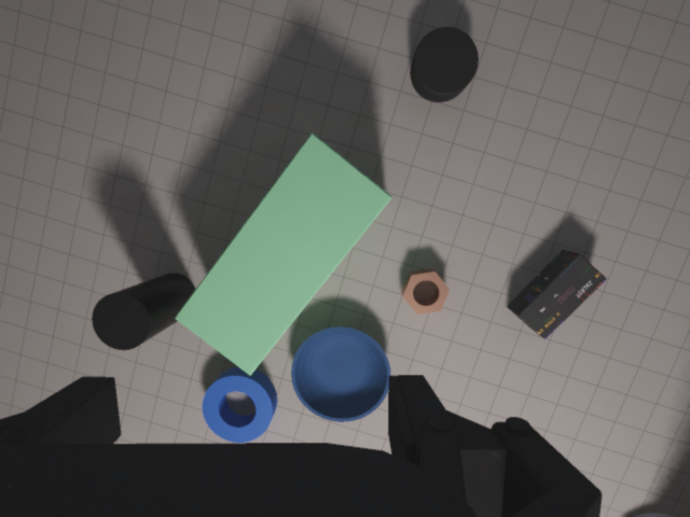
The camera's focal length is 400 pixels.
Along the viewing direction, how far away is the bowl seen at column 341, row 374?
13.3 inches

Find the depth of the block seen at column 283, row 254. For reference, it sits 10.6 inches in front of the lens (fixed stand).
10.6 inches

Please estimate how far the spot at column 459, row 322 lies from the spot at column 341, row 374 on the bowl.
4.5 inches

